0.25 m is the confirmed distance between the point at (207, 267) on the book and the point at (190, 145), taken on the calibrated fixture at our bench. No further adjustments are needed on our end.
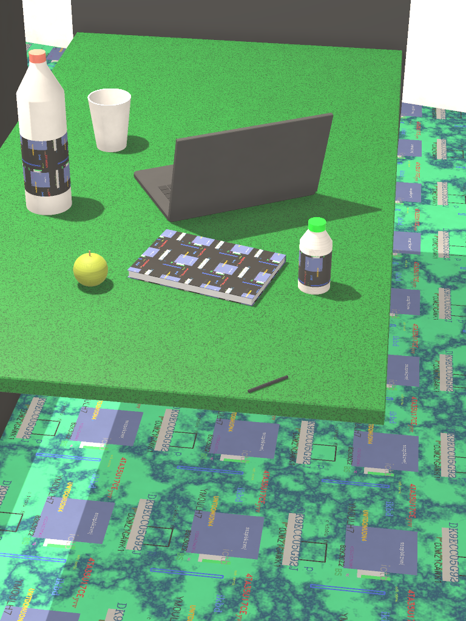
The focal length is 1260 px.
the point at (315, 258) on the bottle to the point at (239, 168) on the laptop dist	0.34 m
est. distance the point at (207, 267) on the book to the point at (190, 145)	0.25 m
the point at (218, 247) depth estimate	2.52 m
